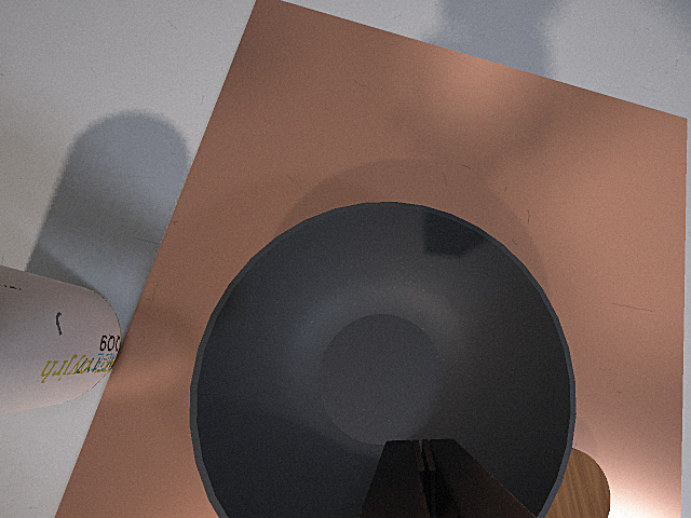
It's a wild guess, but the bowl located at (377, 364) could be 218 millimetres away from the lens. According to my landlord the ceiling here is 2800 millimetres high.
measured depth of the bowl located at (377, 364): 240 millimetres
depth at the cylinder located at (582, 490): 207 millimetres
